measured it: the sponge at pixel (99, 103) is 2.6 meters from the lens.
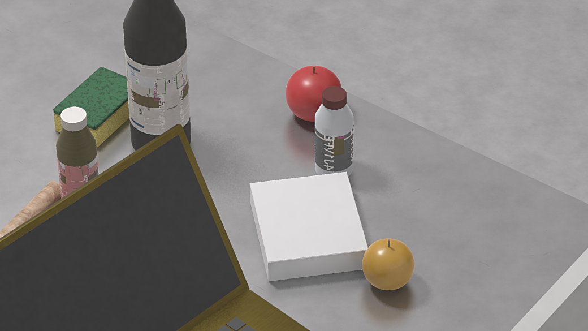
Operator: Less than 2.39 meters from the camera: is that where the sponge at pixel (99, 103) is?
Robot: No
